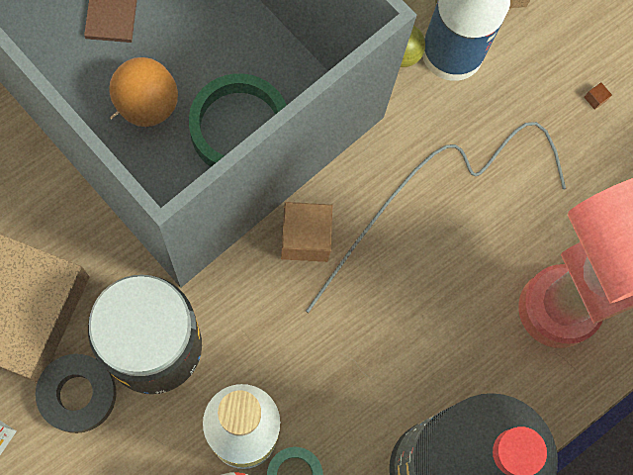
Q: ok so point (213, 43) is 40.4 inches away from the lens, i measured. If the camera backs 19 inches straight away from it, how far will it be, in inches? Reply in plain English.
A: That comes to 59.4 inches.
